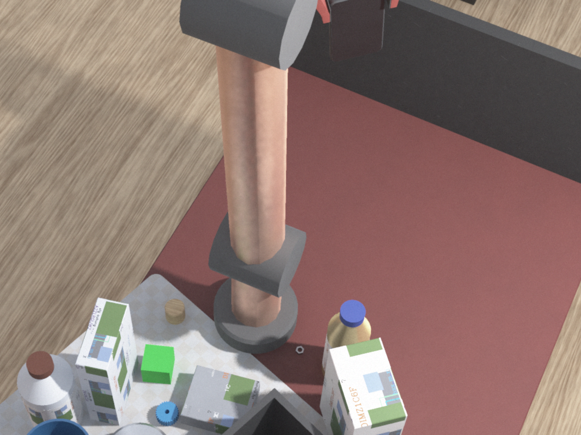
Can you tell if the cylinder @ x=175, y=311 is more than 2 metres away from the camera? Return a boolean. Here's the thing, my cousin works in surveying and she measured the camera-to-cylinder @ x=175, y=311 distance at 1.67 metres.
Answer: false
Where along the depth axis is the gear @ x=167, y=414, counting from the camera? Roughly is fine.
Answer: 1.6 metres
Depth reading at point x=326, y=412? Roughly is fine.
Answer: 1.59 metres
